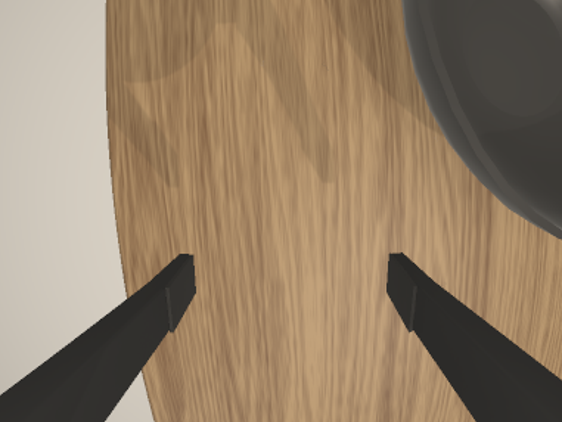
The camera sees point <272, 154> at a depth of 17.7 cm.
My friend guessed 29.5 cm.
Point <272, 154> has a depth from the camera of 17.7 cm.
